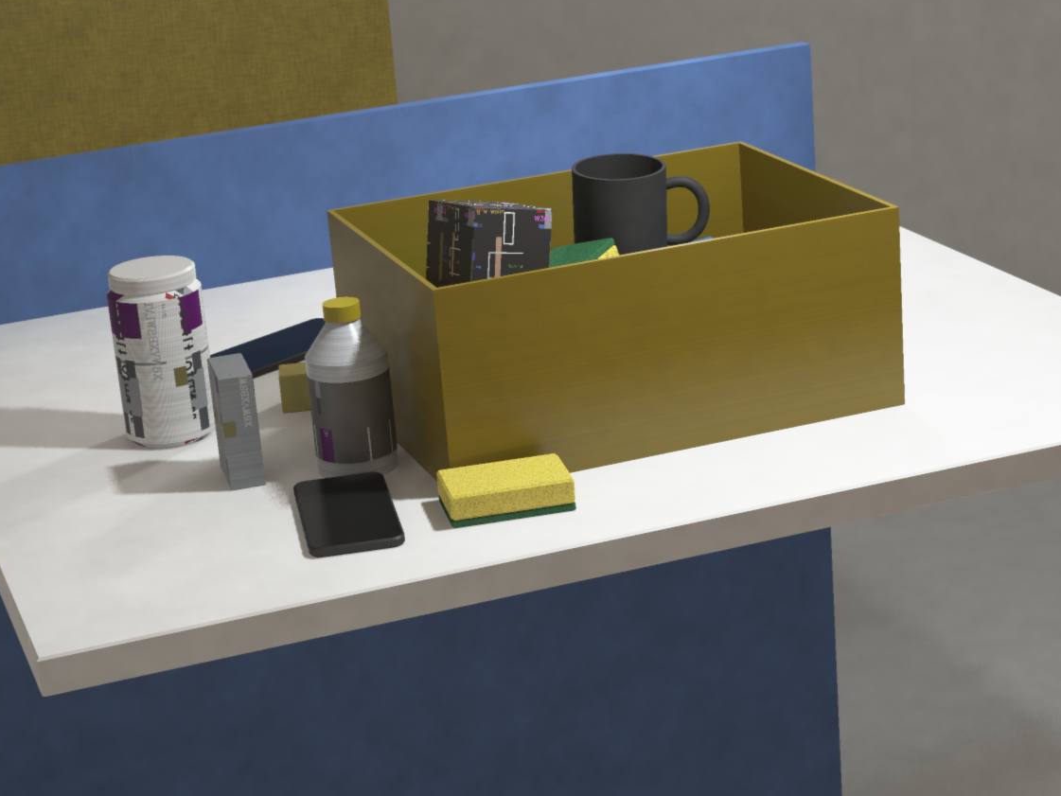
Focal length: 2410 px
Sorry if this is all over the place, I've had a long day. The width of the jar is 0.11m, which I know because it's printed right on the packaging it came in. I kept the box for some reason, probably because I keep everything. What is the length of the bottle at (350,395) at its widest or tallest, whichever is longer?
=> around 0.2m
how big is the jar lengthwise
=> around 0.23m
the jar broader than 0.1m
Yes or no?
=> yes
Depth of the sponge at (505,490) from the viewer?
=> around 2.54m
